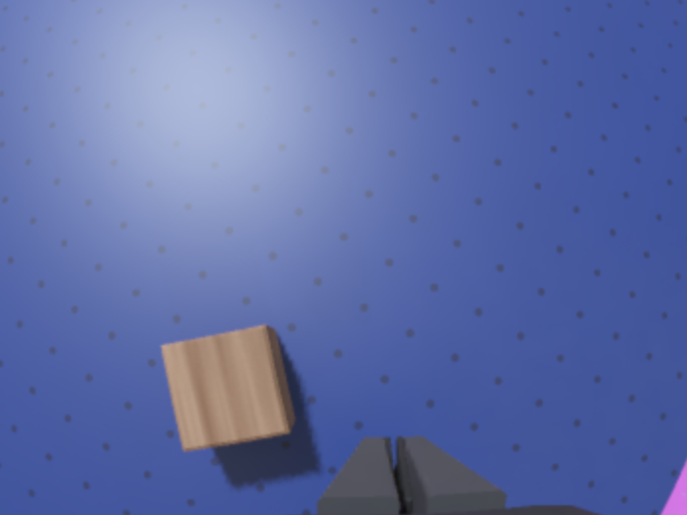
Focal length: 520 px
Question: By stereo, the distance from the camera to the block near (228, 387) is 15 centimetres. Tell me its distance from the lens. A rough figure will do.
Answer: 15 centimetres

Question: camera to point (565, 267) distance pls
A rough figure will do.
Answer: About 19 centimetres

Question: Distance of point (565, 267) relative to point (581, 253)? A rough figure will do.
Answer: About 1 centimetre

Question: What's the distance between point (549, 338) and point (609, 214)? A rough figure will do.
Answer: About 6 centimetres

